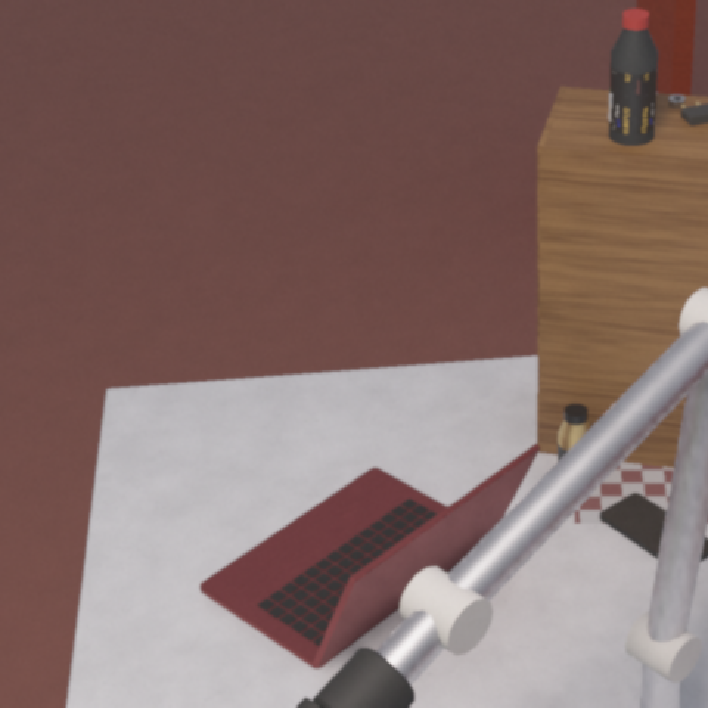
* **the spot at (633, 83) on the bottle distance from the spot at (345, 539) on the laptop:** 0.66 m
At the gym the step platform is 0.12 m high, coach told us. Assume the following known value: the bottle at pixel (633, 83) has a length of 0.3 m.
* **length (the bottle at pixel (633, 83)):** 0.3 m
